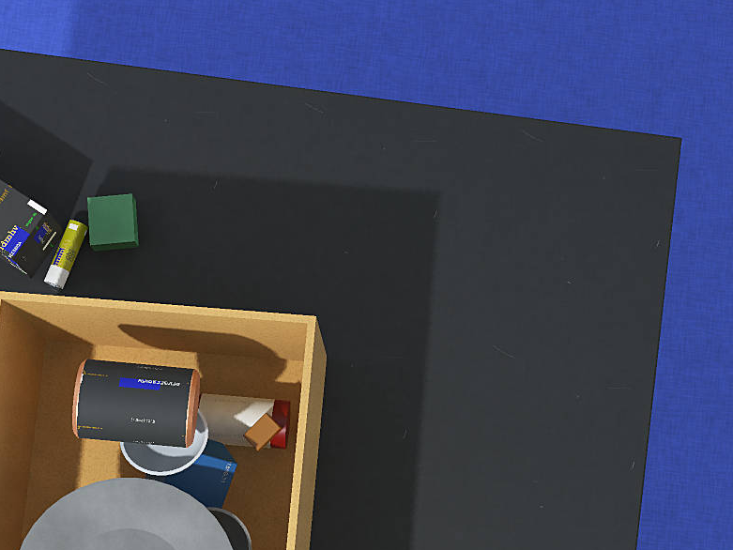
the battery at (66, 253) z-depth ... 1.94 metres
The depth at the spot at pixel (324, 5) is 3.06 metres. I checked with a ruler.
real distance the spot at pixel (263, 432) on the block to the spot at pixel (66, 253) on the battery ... 0.31 metres
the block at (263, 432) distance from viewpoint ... 1.95 metres
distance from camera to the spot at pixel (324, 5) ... 3.06 metres
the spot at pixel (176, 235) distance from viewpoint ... 2.08 metres
